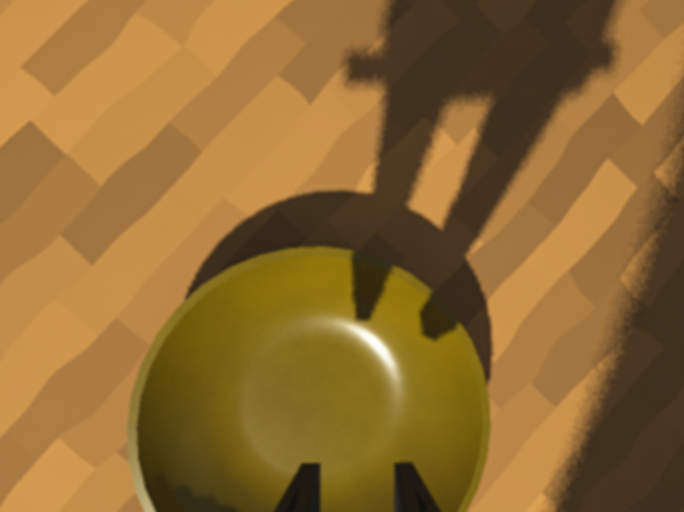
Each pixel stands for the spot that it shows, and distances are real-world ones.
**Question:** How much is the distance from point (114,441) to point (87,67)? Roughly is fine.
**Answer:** 14 cm

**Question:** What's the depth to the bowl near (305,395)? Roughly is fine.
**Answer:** 23 cm

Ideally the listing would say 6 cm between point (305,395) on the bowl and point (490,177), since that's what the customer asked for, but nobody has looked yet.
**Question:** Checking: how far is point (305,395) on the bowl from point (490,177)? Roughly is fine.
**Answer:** 11 cm

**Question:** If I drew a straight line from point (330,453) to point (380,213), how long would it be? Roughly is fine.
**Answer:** 9 cm

